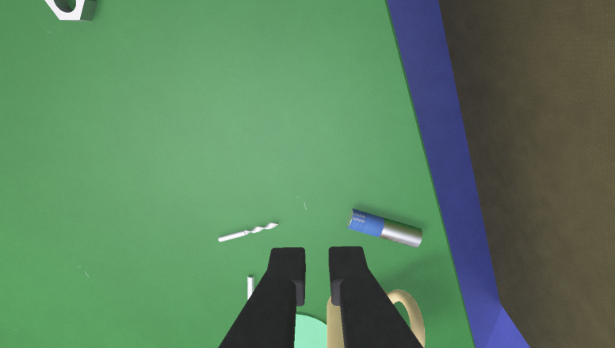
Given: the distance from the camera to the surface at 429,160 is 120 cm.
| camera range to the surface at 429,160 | 120 cm |
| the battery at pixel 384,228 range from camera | 27.7 cm |
